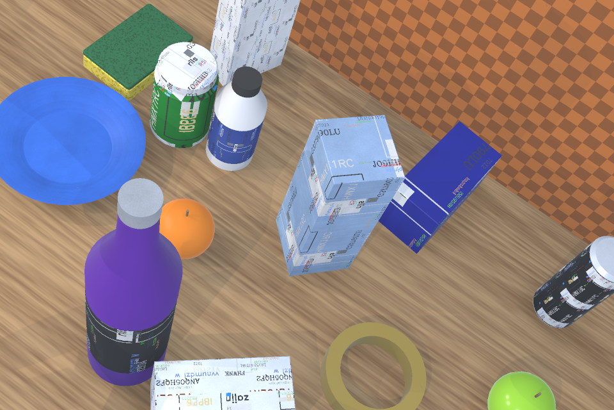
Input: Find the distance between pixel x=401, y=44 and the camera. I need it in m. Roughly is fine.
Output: 1.38 meters
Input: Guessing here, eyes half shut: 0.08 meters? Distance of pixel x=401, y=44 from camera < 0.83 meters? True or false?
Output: False
